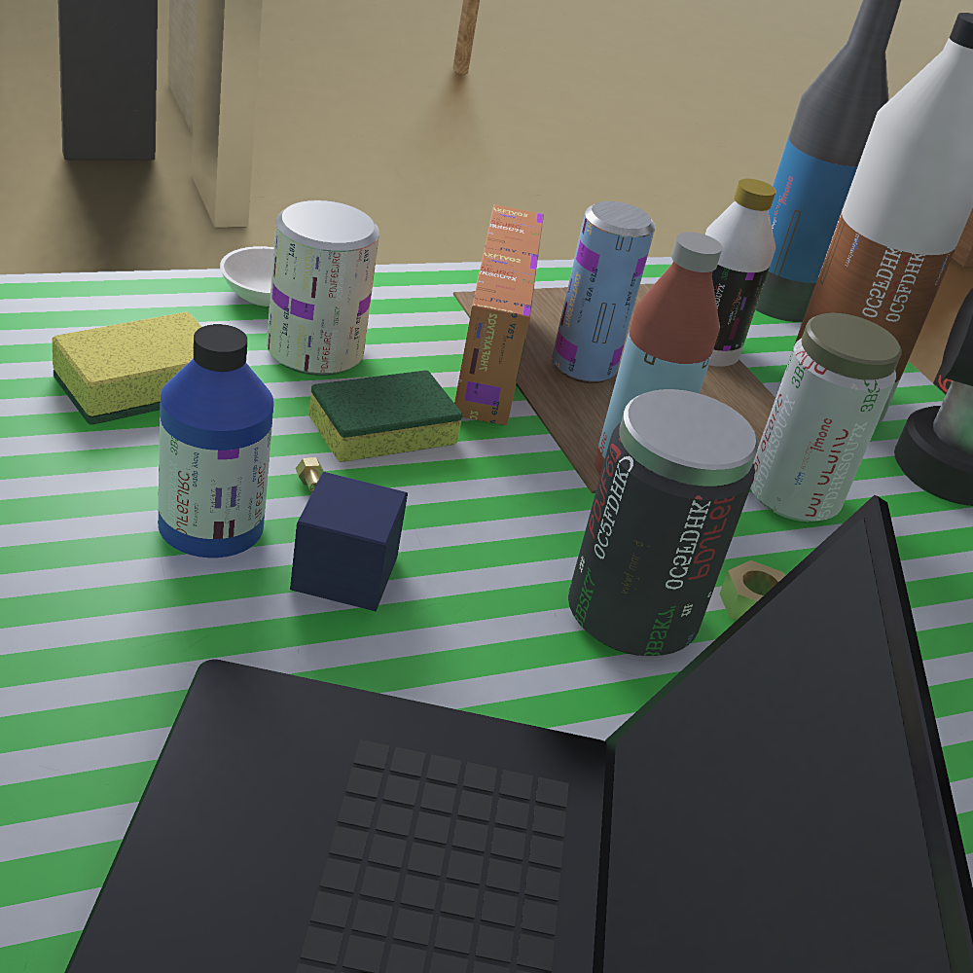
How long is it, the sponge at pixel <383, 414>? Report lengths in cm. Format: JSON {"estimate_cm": 10}
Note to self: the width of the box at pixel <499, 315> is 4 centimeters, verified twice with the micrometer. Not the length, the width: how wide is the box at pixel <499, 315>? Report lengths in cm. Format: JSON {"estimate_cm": 4}
